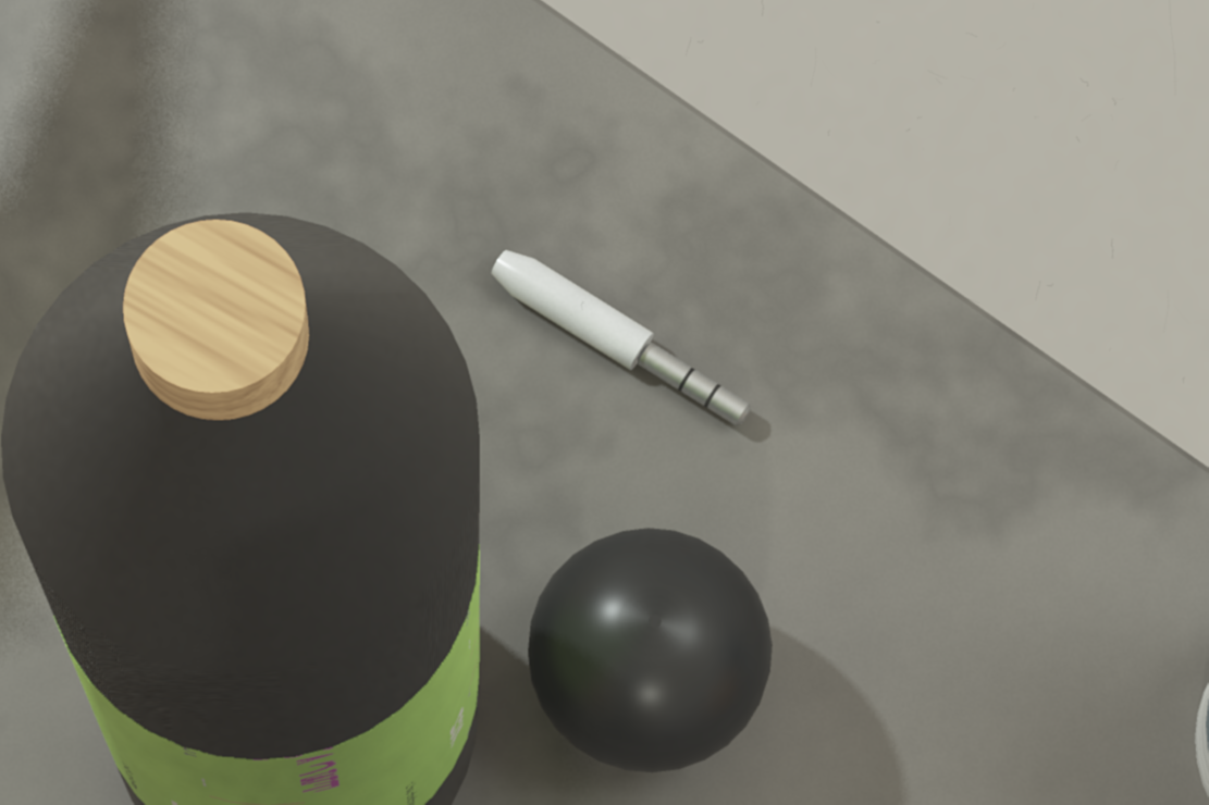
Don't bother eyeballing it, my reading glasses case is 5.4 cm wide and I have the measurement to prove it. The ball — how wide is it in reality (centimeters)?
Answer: 5.5 cm
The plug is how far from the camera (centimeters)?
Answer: 97.8 cm
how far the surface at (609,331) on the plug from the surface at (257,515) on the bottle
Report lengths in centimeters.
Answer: 29.2 cm
